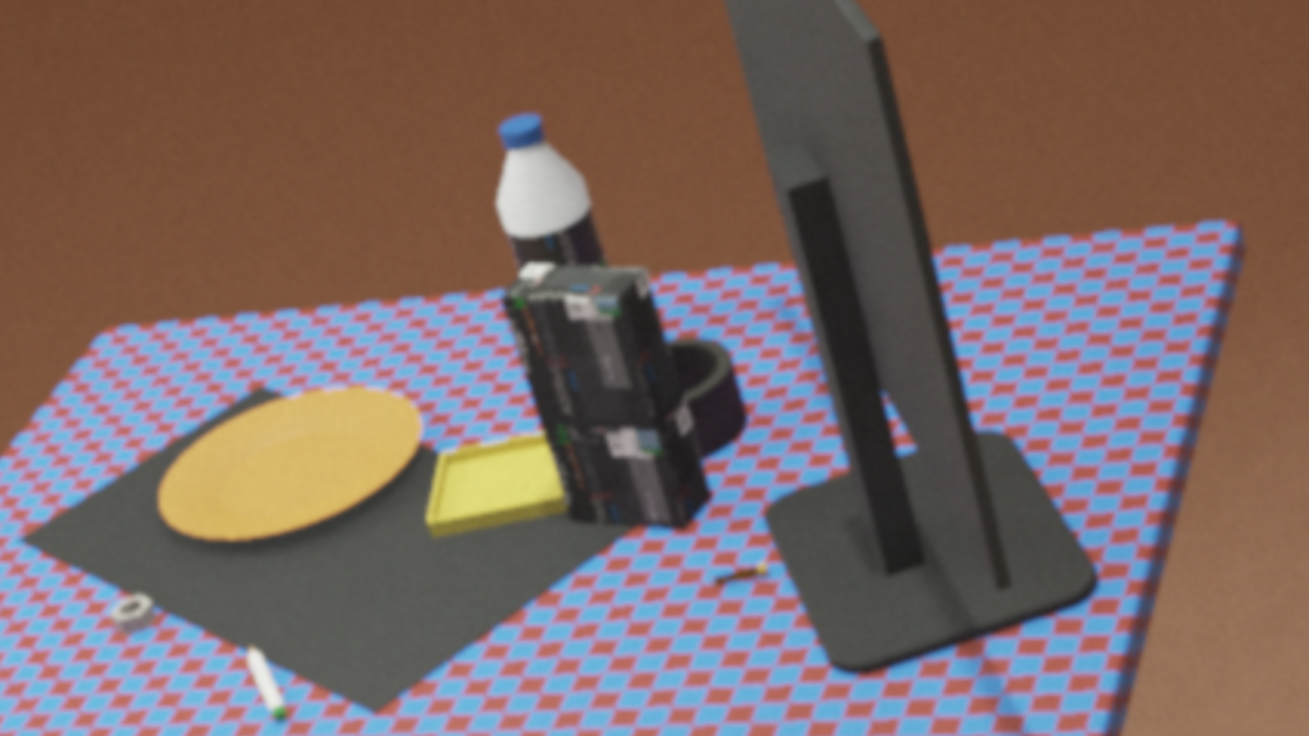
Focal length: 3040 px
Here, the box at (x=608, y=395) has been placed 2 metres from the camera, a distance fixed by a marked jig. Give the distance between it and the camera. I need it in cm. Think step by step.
Depth = 200.0 cm, as given
So the depth is 200.0 cm.
